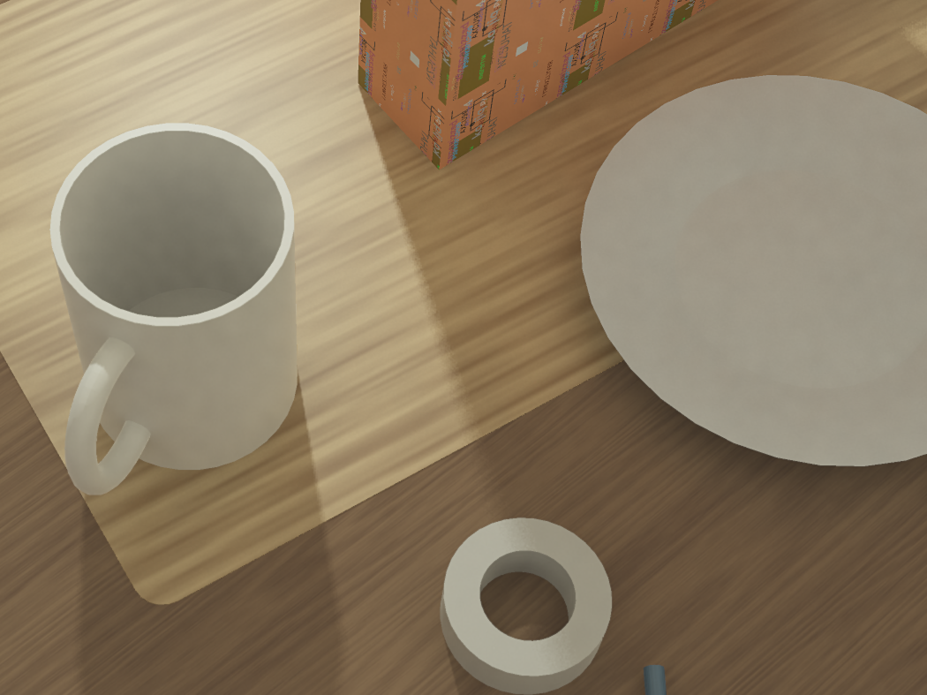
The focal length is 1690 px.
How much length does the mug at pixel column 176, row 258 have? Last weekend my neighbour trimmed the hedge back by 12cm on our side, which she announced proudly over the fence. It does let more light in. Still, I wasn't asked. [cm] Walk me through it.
Distance from the camera: about 57.6 cm
Opposite edges: (165, 123), (187, 469)
Size in pixels = sqrt((187 - 165)^2 + (469 - 123)^2) = 347 px
Actual size = distance from the camera * size in pixels / focal length = 57.6 * 347 / 1690 = 11.8 cm
